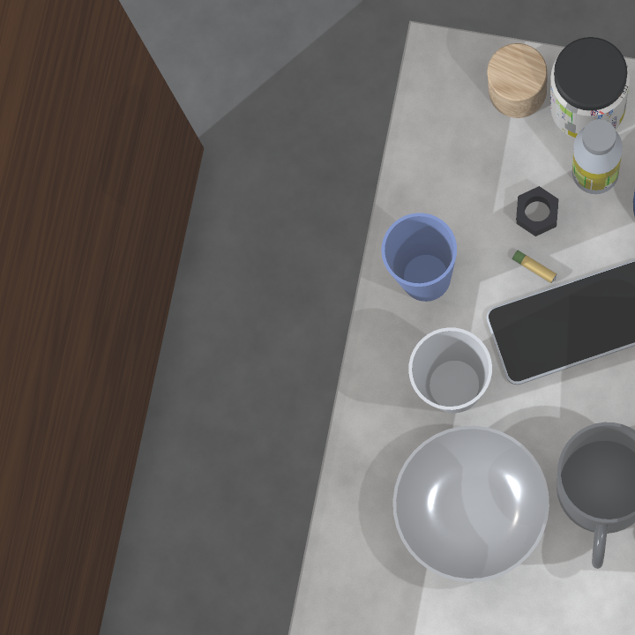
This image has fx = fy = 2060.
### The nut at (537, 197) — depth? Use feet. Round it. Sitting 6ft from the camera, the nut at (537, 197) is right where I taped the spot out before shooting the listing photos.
You said it's 6ft.

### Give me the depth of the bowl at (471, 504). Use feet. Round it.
6ft.

